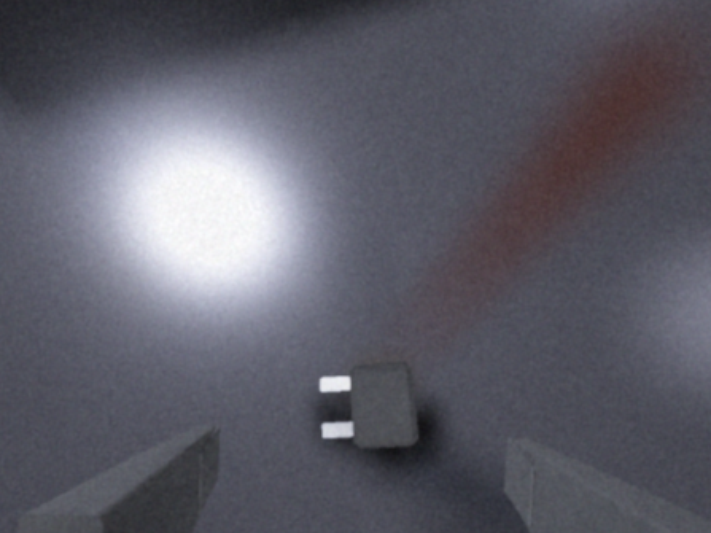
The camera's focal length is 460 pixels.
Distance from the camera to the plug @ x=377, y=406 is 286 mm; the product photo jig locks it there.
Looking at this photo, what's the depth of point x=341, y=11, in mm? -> 392 mm
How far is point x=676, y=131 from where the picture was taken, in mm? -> 351 mm
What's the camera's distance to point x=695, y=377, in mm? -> 309 mm
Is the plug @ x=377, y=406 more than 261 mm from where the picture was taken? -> Yep
